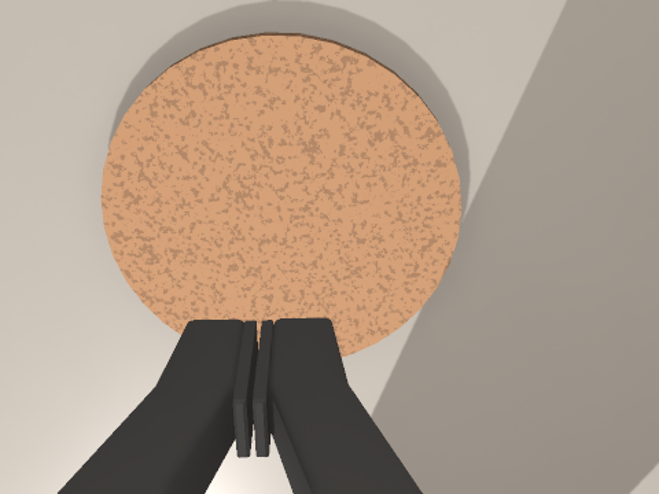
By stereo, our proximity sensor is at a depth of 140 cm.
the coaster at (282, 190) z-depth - 18.7 cm.
